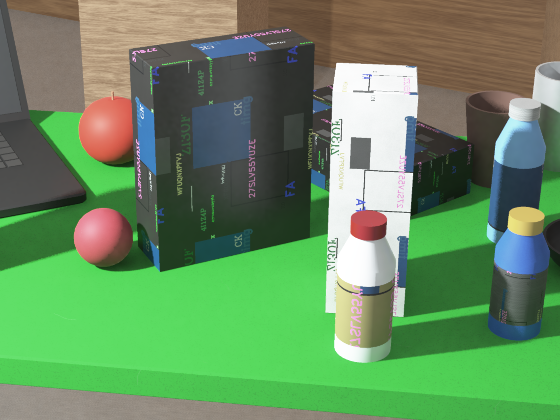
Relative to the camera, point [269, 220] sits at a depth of 1193 millimeters.
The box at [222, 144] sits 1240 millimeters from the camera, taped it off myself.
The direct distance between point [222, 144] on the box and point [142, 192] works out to 103 millimeters.
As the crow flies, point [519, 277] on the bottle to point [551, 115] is 417 millimeters.
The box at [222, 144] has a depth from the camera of 1240 millimeters.
